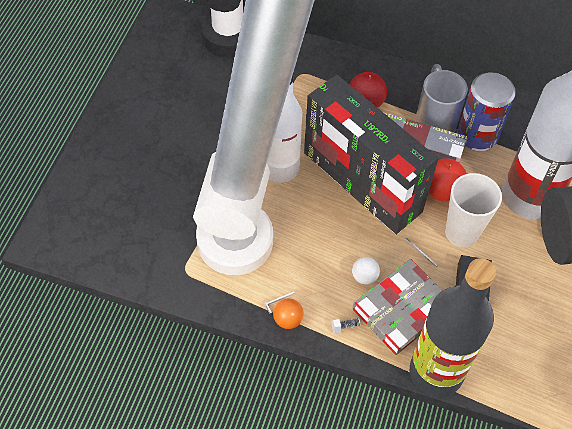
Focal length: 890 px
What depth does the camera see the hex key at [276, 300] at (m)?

1.271 m

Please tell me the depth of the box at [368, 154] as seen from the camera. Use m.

1.248 m

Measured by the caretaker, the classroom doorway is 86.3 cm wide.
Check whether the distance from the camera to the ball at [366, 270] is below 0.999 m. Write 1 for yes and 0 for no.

0

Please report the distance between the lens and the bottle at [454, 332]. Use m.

1.039 m

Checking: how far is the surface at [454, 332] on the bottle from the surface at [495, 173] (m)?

0.43 m

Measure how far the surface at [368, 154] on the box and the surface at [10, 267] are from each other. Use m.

0.554 m

